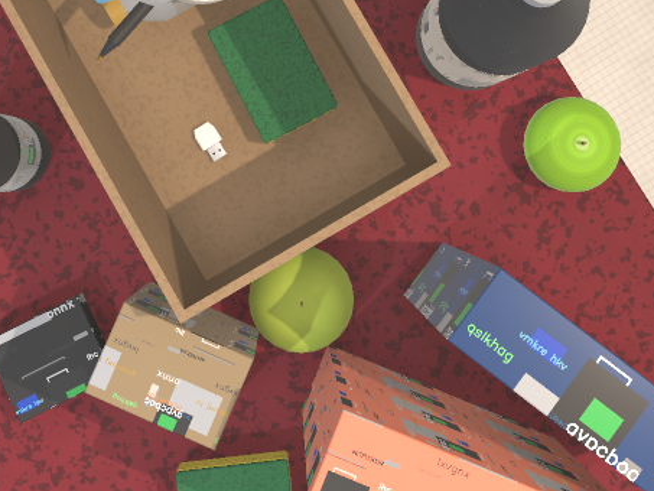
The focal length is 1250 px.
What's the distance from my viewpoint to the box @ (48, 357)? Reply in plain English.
The camera sees the box @ (48, 357) at a depth of 98.3 centimeters.
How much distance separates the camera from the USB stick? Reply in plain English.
The distance between the lens and the USB stick is 101.6 centimeters.
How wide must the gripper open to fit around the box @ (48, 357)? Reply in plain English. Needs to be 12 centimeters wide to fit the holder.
For the box @ (48, 357), the width is 8.5 centimeters.
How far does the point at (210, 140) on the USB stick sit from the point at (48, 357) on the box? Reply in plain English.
The vector from the point at (48, 357) on the box to the point at (210, 140) on the USB stick has a length of 21.2 centimeters.
